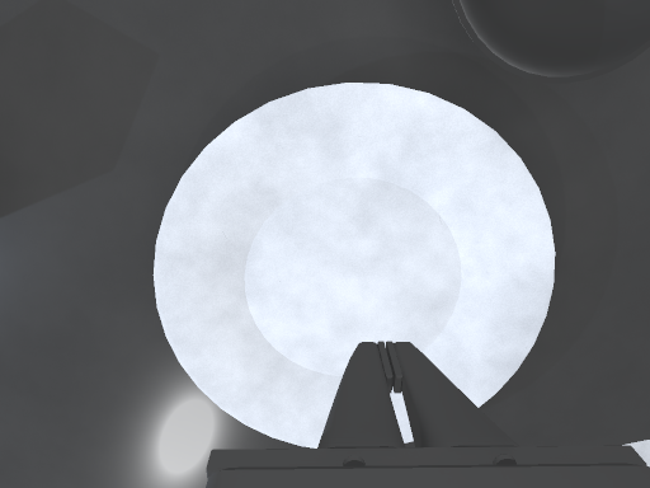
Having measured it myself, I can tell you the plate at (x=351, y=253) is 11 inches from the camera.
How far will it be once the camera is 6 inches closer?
5 inches
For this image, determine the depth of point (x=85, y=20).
9 inches
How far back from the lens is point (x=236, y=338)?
12 inches
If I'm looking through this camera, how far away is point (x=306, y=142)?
10 inches
